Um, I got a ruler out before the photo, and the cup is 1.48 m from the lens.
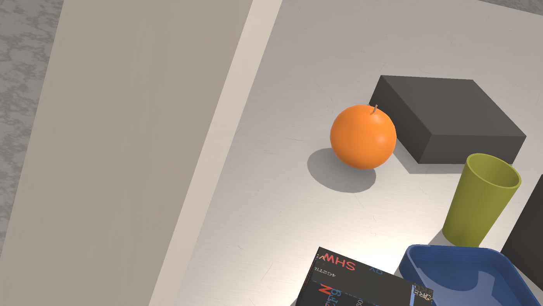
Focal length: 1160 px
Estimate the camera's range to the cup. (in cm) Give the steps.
Depth ~ 148.0 cm, as given
No estimate is needed, so the answer is 148.0 cm.
